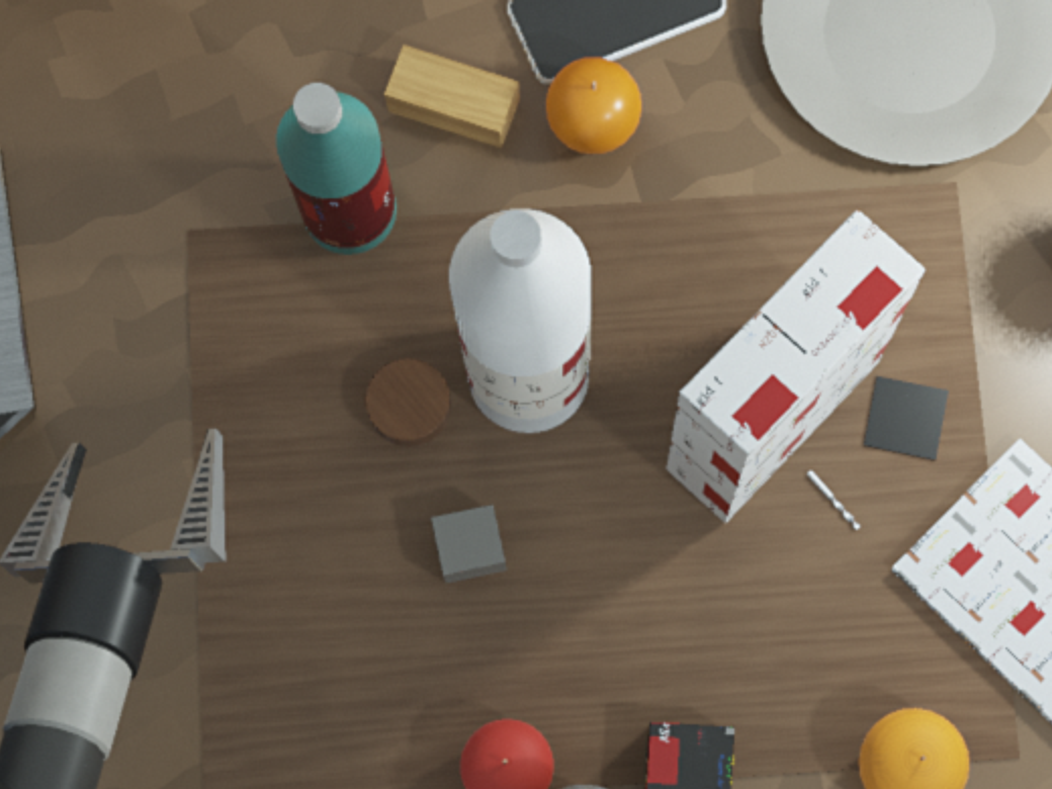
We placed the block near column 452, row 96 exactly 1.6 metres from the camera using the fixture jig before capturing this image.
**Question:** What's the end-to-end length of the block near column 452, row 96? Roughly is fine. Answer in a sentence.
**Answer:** The longest visible dimension of the block near column 452, row 96 is 0.1 metres.

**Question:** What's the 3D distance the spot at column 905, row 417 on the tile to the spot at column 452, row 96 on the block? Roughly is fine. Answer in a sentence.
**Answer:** In the real scene, the spot at column 905, row 417 on the tile and the spot at column 452, row 96 on the block are separated by 0.4 metres, point to point.

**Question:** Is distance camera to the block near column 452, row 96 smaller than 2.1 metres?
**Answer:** yes

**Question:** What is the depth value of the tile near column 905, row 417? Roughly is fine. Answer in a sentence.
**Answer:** The tile near column 905, row 417 has a depth from the camera of 1.6 metres.

